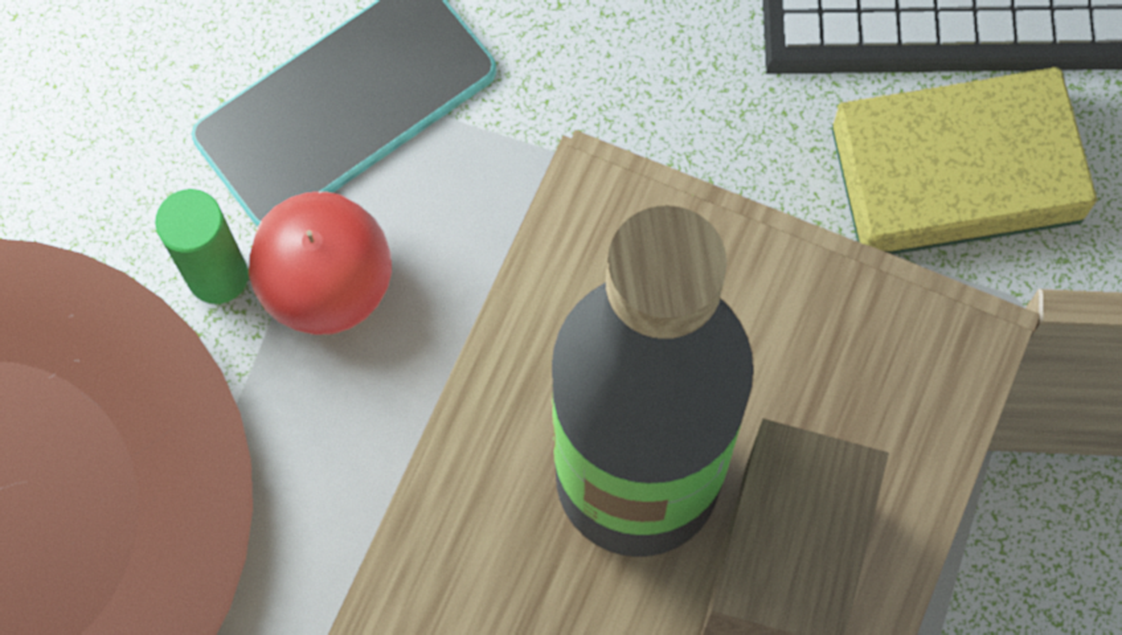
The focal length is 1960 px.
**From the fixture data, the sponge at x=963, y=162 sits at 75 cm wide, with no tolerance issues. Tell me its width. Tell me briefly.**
That 75 cm doesn't fit this picture. I'd estimate 75 mm.

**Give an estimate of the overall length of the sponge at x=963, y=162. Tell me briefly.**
My estimate is 114 mm.

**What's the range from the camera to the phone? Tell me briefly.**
I'd estimate 959 mm.

